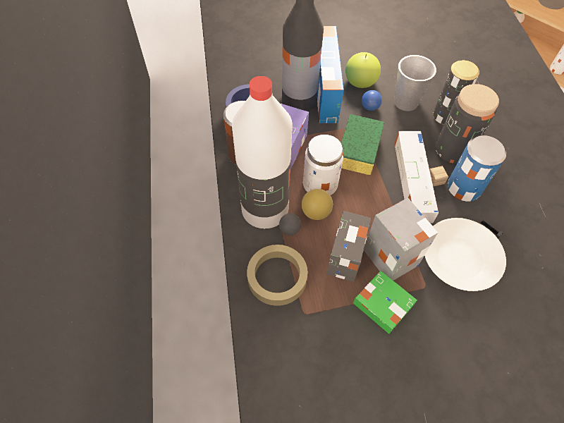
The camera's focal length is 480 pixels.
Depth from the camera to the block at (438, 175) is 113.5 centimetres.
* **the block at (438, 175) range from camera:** 113.5 centimetres
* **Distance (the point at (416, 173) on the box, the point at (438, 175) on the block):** 5.9 centimetres
